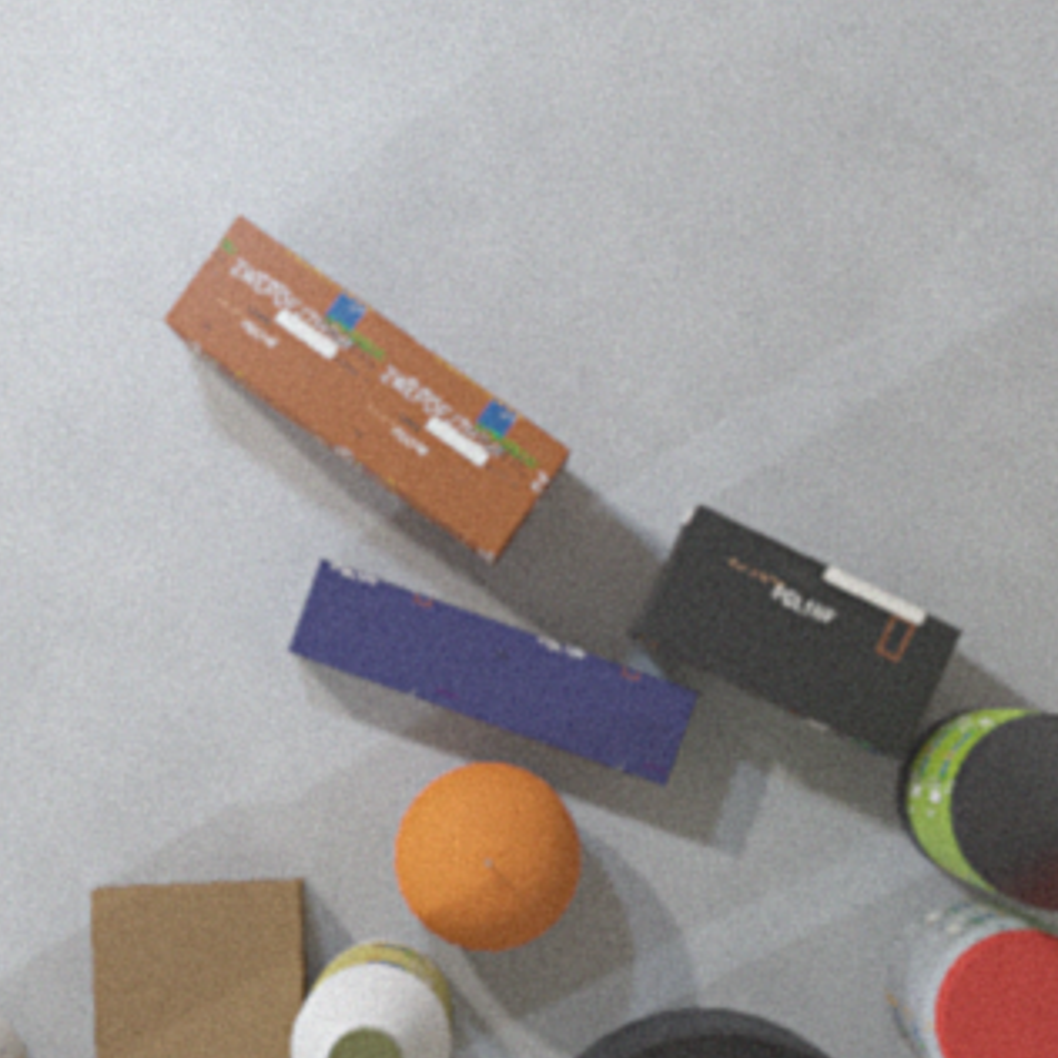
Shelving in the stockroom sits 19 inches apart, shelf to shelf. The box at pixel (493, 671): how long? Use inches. 6.8
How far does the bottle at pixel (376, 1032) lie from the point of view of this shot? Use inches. 43
